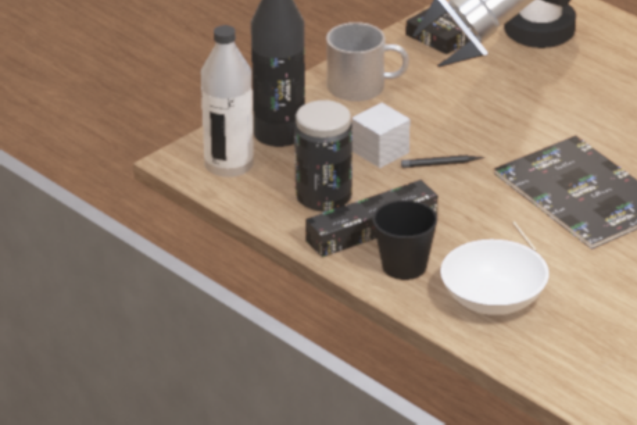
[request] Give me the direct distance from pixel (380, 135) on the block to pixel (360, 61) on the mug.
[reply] 0.6 feet
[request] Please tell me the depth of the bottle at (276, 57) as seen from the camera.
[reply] 11 feet
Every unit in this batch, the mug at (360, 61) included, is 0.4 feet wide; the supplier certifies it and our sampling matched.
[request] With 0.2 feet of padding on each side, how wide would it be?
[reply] 0.8 feet
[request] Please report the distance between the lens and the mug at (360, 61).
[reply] 11.6 feet
